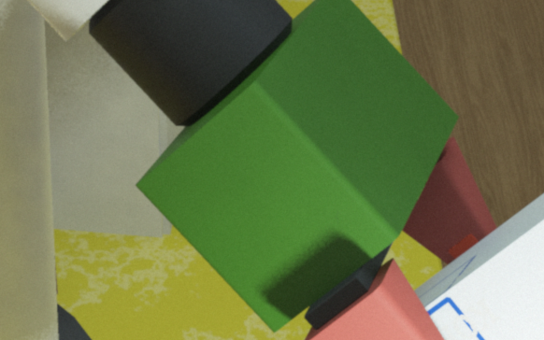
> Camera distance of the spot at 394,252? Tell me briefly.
119 centimetres or so.
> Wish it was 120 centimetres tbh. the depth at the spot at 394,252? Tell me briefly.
Somewhere near 119 centimetres.
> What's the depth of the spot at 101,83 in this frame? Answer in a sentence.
Its depth is about 112.5 centimetres.
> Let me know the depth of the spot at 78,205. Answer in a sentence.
The camera is 118.9 centimetres from the spot at 78,205.
